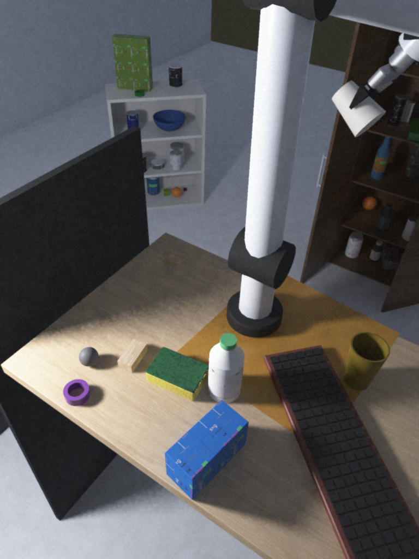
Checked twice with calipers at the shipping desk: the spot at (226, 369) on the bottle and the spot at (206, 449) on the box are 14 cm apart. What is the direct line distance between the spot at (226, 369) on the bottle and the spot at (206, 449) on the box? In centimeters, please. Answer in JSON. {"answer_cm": 14}
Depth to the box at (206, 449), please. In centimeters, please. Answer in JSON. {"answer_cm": 74.2}
